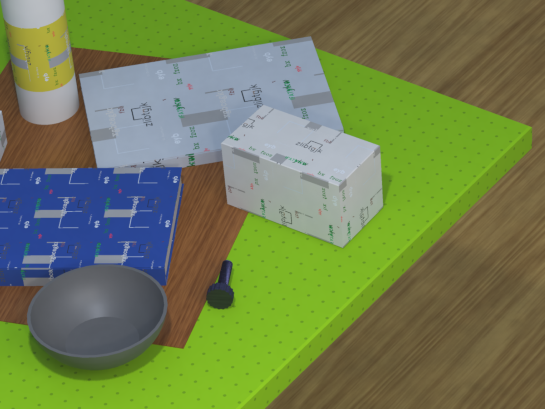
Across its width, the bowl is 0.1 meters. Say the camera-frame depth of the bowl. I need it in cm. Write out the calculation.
True size ~ 10.0 cm (given)
Edges: (27, 317), (165, 317)
Size in the image = 165 - 27 = 138 px
Focal length ~ 2250 px
Depth = focal length * true size / size in the image = 2250 * 10.0 / 138 = 163.0 cm
